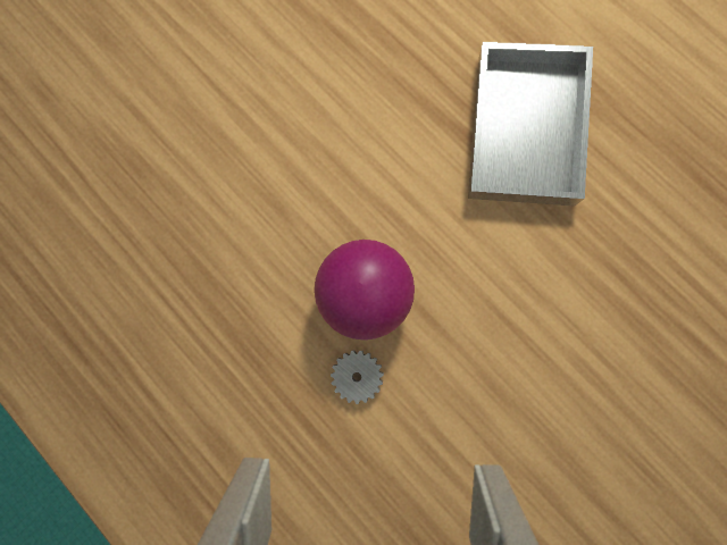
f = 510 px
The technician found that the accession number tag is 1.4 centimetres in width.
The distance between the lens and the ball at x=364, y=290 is 26.2 centimetres.
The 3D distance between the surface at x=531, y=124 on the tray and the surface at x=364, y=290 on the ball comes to 15.4 centimetres.
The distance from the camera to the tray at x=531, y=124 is 31.7 centimetres.
